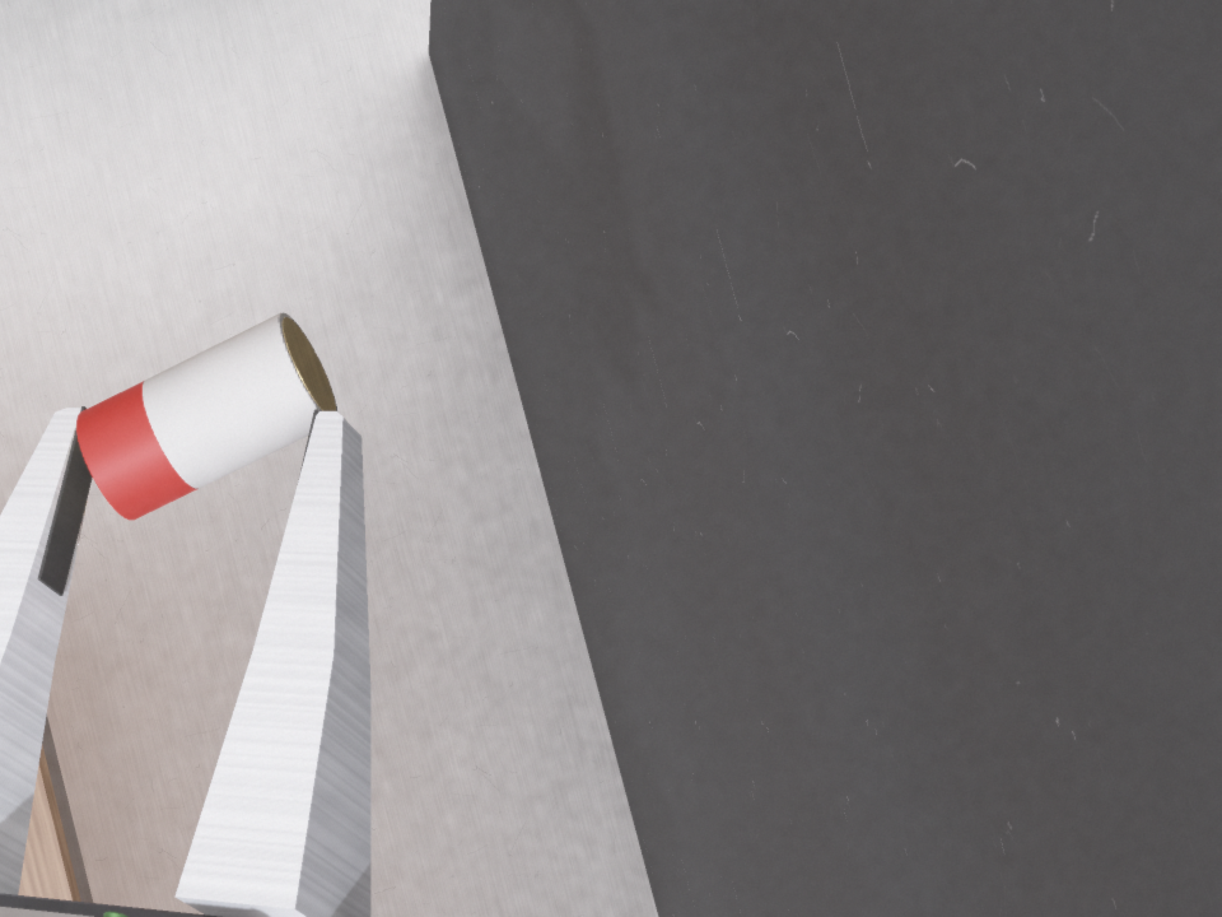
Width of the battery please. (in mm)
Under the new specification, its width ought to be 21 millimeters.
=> roughly 25 millimeters
